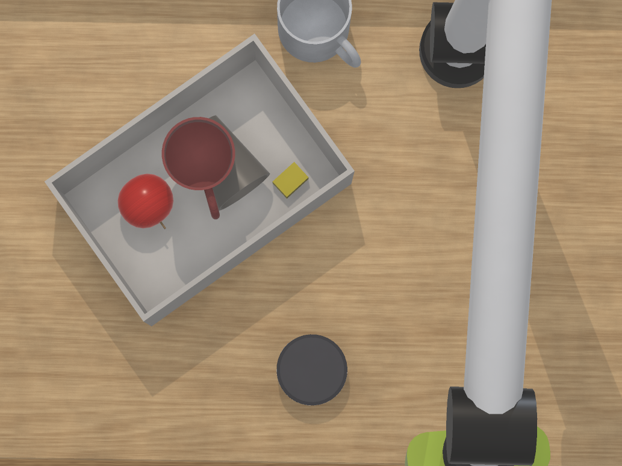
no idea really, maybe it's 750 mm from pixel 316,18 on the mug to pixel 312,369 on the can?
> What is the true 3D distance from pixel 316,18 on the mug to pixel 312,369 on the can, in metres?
Around 0.44 metres.
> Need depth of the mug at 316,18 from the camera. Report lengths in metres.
Around 2.23 metres.
